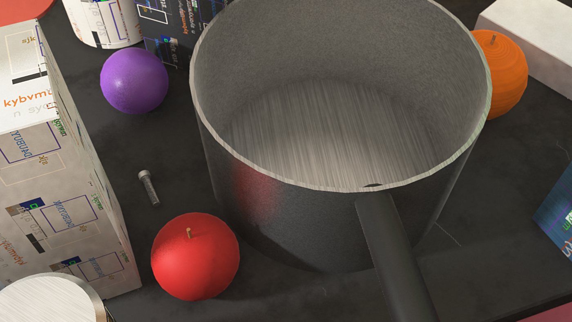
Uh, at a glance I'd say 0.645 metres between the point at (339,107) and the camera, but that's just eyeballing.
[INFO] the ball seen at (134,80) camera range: 0.464 metres
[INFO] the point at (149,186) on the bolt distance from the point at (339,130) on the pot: 0.166 metres
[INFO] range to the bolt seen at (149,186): 0.454 metres
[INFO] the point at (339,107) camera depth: 0.507 metres
